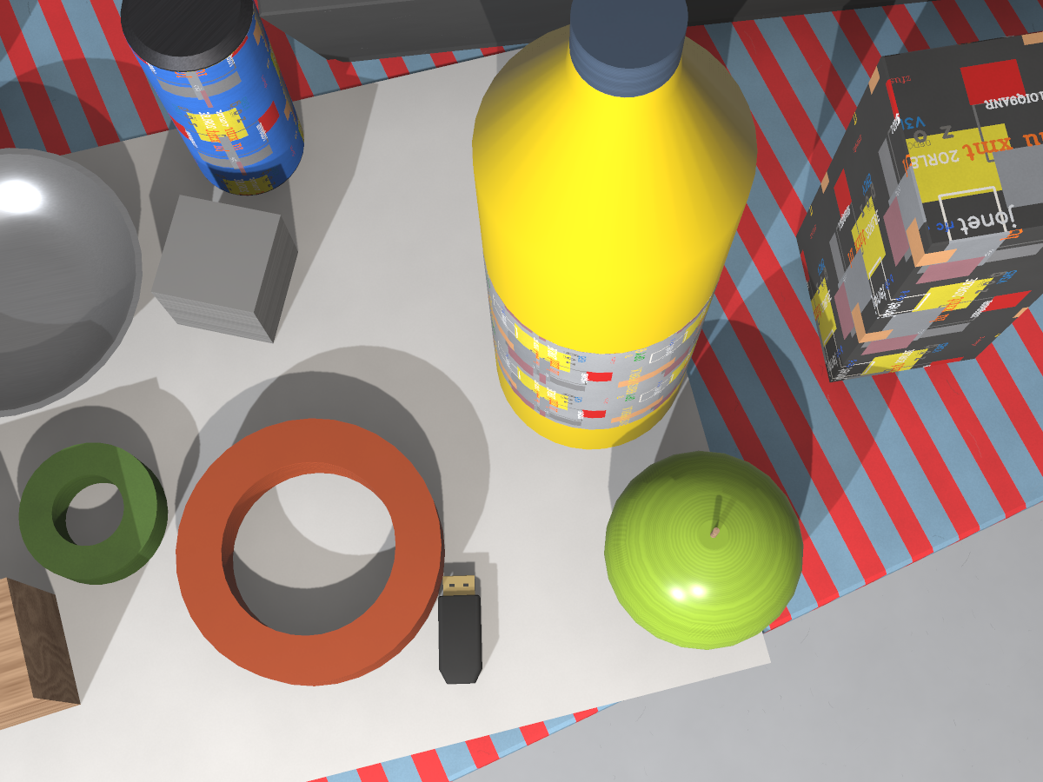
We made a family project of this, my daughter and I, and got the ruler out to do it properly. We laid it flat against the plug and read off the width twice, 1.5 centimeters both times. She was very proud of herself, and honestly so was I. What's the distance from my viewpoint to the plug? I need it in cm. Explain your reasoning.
Real size = 1.5 cm, as given
Endpoints: (438, 630), (480, 629)
Apparent size = √((480 - 438)² + (630 - 629)²) = 42 px
Focal length ≈ 1420 px
Distance = focal length × real size / apparent size = 1420 × 1.5 / 42 = 50.7 cm
